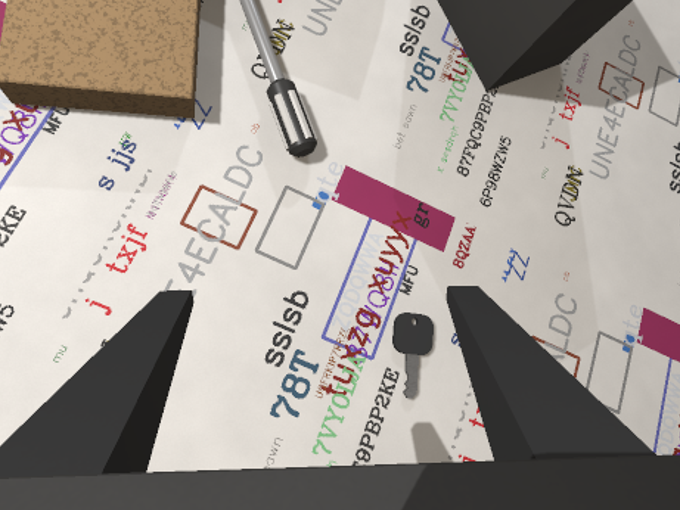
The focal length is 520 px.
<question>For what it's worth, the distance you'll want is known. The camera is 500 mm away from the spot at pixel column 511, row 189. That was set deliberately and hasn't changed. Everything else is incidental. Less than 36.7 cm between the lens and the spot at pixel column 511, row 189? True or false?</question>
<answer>false</answer>
